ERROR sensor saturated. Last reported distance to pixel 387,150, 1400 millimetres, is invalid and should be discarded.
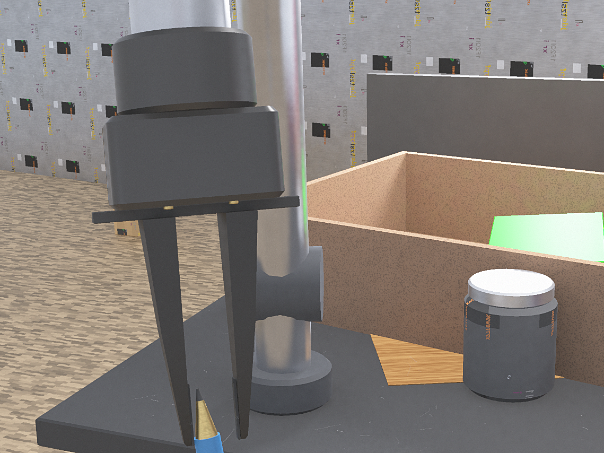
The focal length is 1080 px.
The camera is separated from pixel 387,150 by 1800 millimetres.
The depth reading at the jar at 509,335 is 986 millimetres.
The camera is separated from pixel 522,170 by 1468 millimetres.
